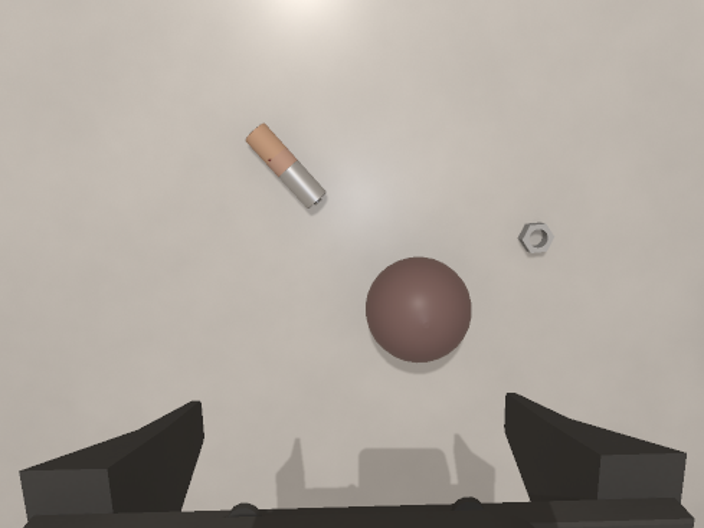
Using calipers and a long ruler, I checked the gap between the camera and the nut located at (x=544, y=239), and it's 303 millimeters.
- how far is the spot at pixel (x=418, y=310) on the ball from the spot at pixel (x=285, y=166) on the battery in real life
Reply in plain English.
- The 3D distance between the spot at pixel (x=285, y=166) on the battery and the spot at pixel (x=418, y=310) on the ball comes to 104 millimeters.
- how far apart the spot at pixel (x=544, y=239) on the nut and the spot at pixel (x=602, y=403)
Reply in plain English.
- From the spot at pixel (x=544, y=239) on the nut to the spot at pixel (x=602, y=403) it is 114 millimeters.
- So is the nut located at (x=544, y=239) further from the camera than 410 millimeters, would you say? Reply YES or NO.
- NO
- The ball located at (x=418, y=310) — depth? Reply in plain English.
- The ball located at (x=418, y=310) sits 256 millimeters from the camera.
